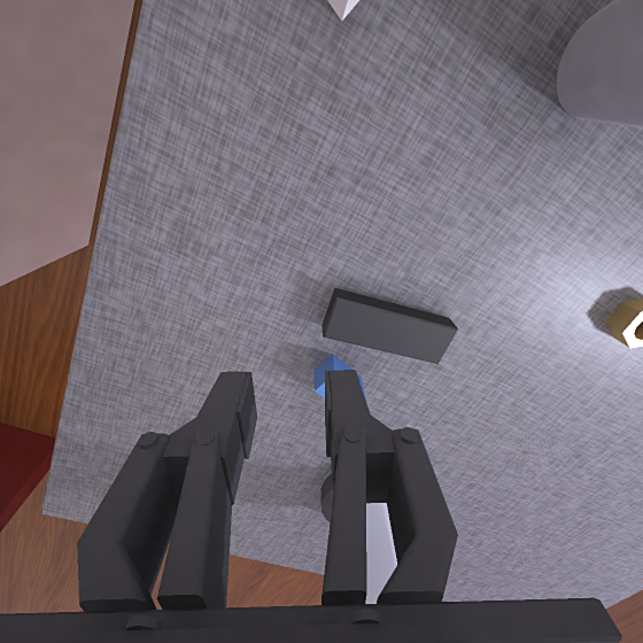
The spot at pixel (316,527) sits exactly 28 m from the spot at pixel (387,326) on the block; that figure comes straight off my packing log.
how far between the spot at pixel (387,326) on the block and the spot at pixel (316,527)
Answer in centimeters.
It looks closer to 28.3 centimeters, so I'd double-check that 28 m.

